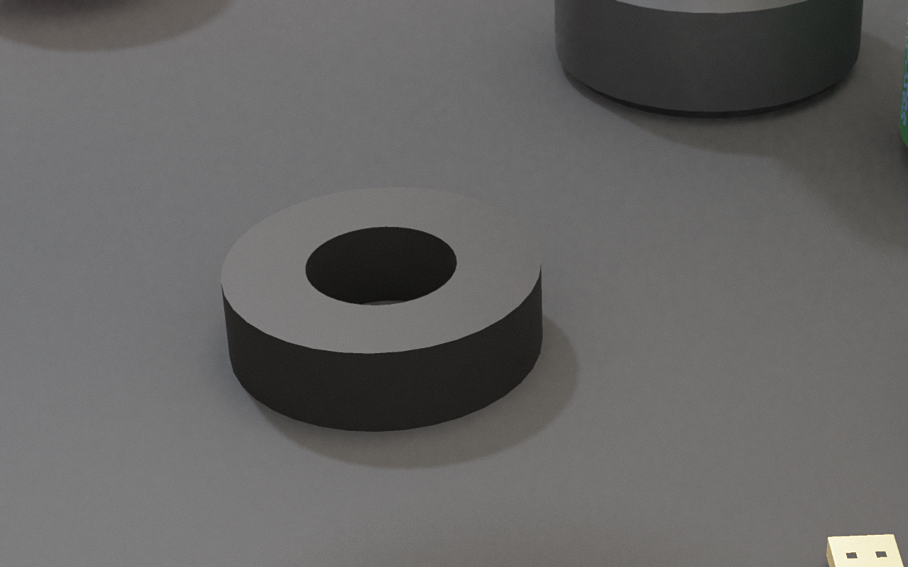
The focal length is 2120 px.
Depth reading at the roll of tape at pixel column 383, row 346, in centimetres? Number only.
42

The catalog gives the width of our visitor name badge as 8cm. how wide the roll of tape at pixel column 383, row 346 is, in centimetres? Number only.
6.5

